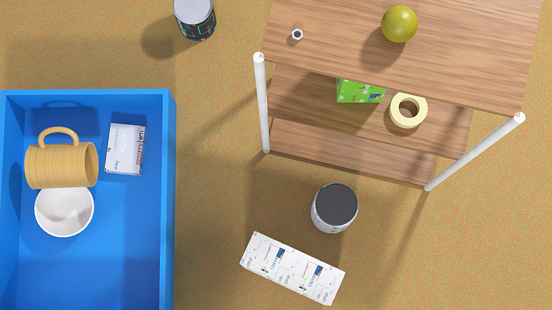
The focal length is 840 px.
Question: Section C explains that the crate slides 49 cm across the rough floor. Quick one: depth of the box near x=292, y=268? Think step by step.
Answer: Real size ~ 16.3 cm
Edge pixels: (246, 248), (338, 290)
Size in pixels = sqrt((338 - 246)**2 + (290 - 248)**2) = 101 px
Depth = focal length * real size / size in pixels = 840 * 16.3 / 101 = 135.6 cm
